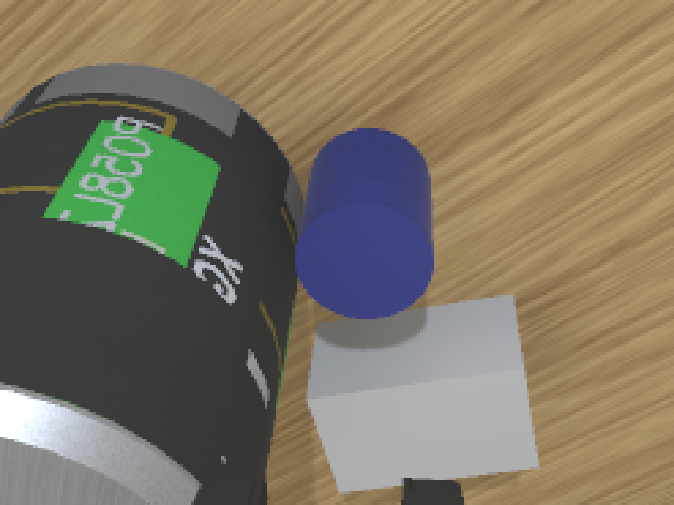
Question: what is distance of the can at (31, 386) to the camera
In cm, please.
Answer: 11.8 cm

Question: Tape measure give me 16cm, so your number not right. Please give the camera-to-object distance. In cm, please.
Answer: 16 cm

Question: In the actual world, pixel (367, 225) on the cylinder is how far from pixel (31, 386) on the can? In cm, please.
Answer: 11.2 cm

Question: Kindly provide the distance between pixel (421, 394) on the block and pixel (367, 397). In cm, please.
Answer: 1.8 cm

